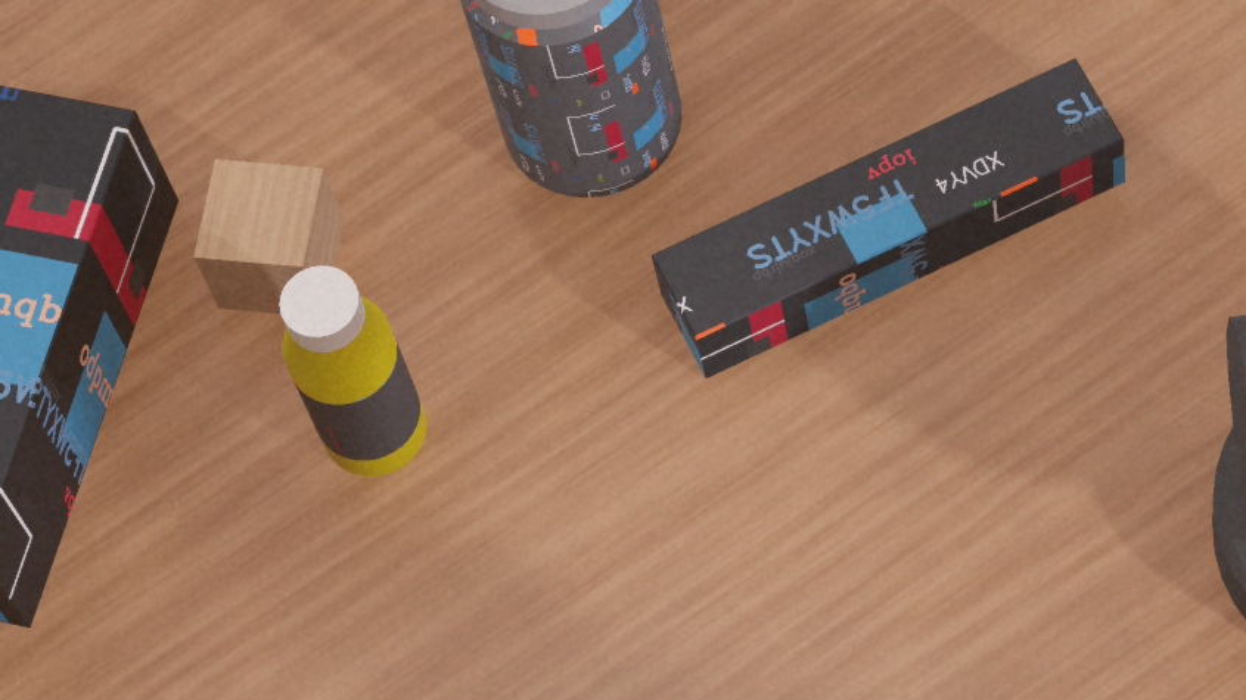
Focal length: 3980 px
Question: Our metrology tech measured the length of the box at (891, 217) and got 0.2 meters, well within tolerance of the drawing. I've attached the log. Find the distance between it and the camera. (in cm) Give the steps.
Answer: Real size = 20.0 cm (from the question)
Endpoints: (674, 318), (1110, 115)
Apparent size = sqrt((1110 - 674)^2 + (318 - 115)^2) = 481 px
Depth = focal length * real size / apparent size = 3980 * 20.0 / 481 = 165.5 cm
